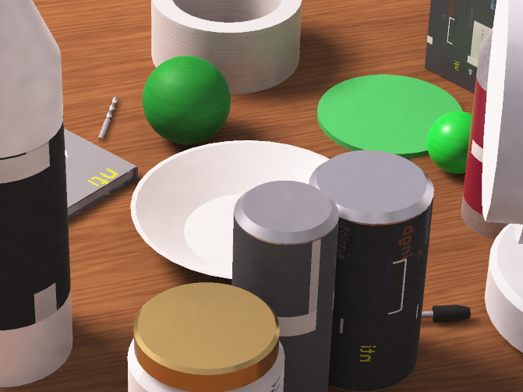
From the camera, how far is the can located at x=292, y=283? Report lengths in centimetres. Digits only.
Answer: 96.1
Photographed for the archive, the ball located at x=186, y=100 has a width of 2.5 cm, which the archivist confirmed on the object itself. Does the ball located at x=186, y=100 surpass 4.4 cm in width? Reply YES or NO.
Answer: NO
